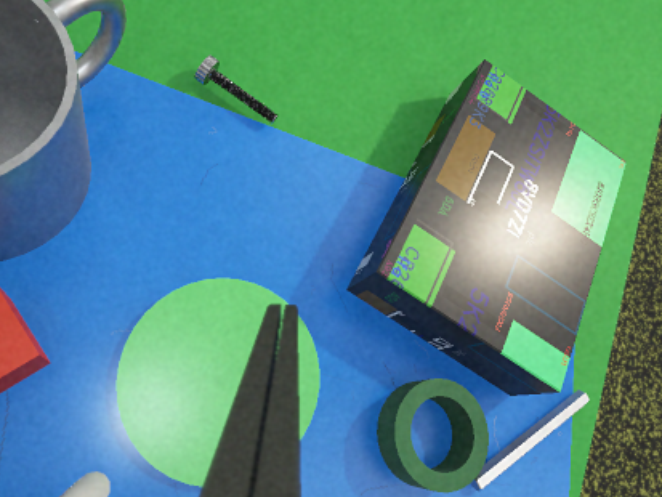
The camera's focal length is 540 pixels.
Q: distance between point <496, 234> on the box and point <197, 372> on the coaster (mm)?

152 millimeters.

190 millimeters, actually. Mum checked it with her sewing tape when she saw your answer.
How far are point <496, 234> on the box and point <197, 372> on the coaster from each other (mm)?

190 millimeters.

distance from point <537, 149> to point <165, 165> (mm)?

241 millimeters.

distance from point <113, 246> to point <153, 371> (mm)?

72 millimeters.

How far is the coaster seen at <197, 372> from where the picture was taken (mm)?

292 millimeters.

